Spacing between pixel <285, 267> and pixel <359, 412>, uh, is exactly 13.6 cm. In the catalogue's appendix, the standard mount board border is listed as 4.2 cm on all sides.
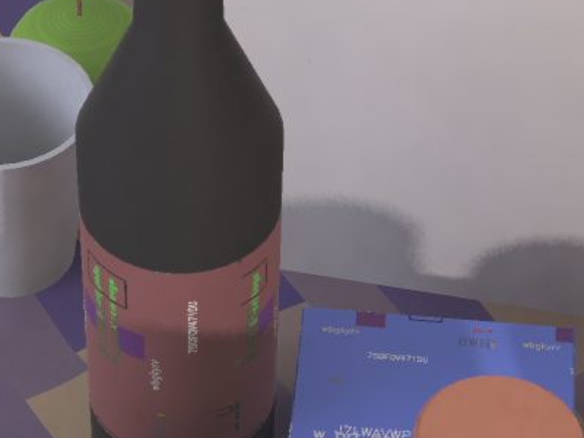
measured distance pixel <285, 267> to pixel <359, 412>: 13.6 cm.
